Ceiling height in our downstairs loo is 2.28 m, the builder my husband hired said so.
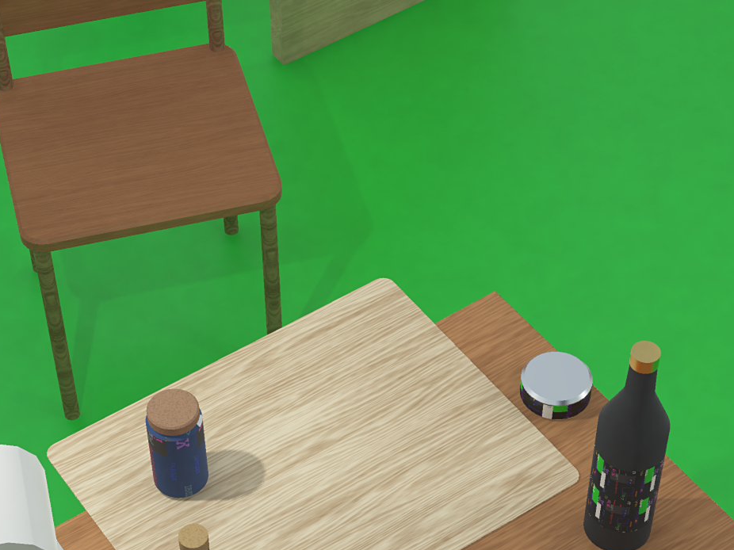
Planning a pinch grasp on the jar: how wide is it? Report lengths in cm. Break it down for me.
Distance ~ 214.1 cm
Endpoints: (149, 446), (205, 440)
Size in pixels = sqrt((205 - 149)**2 + (446 - 440)**2) = 56 px
Focal length ~ 1890 px
Real size = distance * size in pixels / focal length = 214.1 * 56 / 1890 = 6.3 cm
